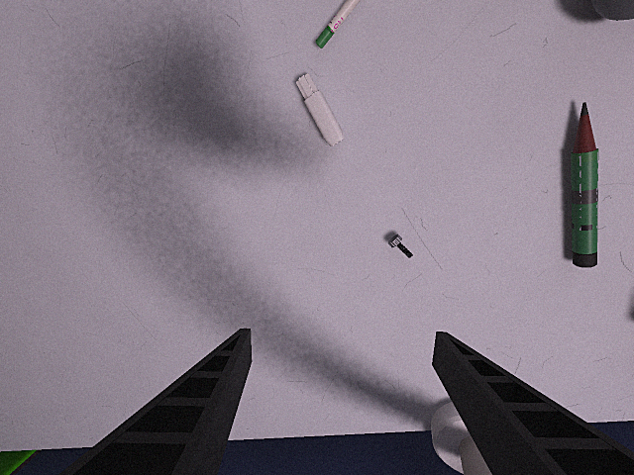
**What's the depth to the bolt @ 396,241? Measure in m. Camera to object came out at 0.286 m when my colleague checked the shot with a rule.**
0.286

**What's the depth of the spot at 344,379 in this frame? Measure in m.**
0.384

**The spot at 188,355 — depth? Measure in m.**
0.45

